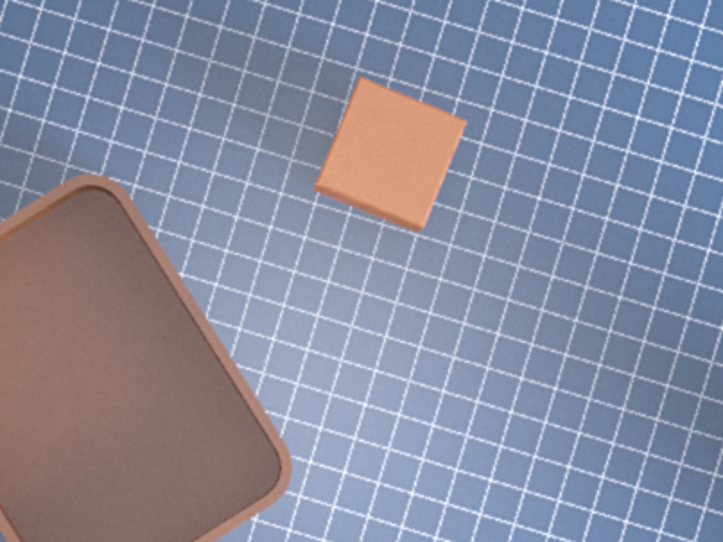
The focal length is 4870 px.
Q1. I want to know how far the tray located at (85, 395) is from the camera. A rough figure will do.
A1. ~7 ft

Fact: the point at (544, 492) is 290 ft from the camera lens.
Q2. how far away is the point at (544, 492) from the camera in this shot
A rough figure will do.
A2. Roughly 7 ft. The 290 ft figure must have the wrong number or unit.

